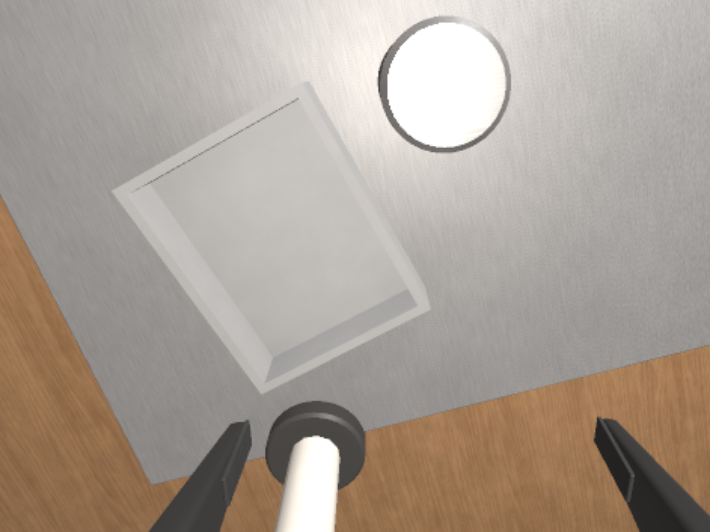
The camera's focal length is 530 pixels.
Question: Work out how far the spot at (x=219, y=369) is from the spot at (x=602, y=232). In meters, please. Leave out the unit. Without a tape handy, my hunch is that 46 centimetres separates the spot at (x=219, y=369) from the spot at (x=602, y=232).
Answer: 0.35

